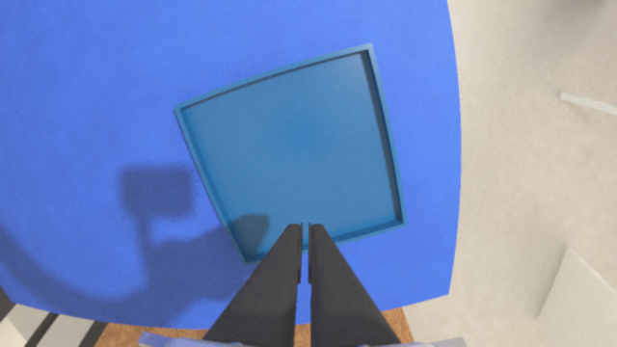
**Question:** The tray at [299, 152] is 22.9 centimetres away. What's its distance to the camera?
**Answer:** 22.9 centimetres

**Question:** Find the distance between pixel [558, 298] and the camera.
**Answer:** 140.7 centimetres

